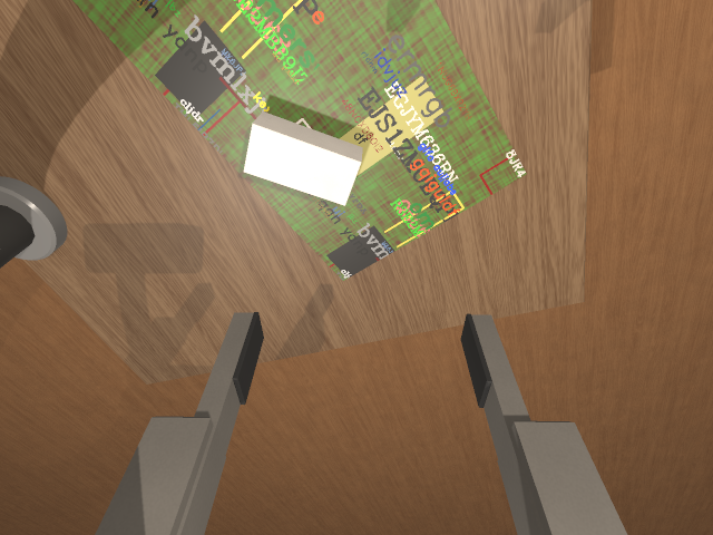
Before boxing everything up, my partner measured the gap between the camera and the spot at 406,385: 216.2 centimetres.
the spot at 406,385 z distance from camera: 216.2 centimetres.
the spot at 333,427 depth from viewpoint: 244.2 centimetres.
